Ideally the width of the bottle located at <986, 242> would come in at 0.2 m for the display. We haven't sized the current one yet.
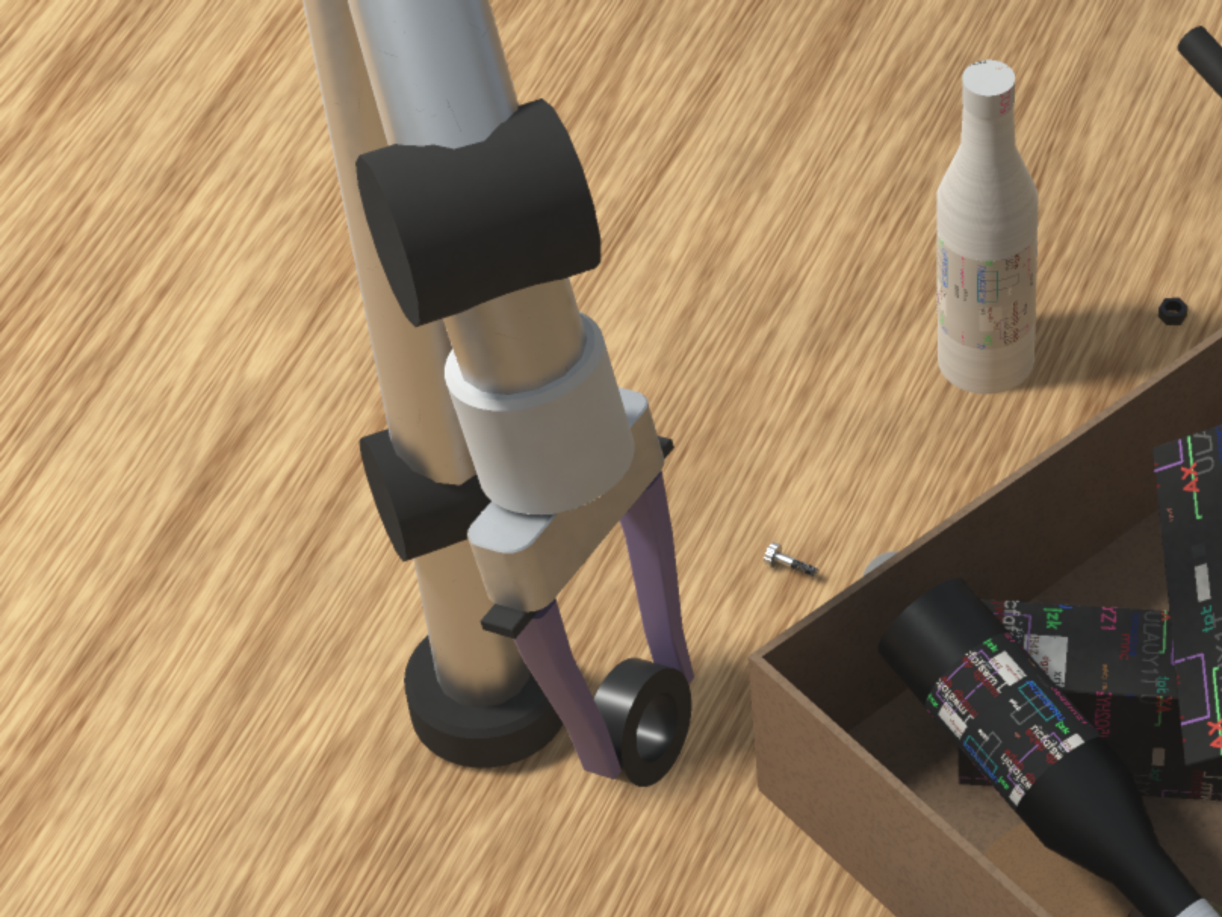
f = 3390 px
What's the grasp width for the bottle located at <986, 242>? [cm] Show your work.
Distance ≈ 198.6 cm
Edge pixels: (936, 226), (1036, 226)
Size in the image = 1036 − 936 = 100 px
Real size = distance × size in the image ÷ focal length = 198.6 × 100 ÷ 3390 = 5.9 cm
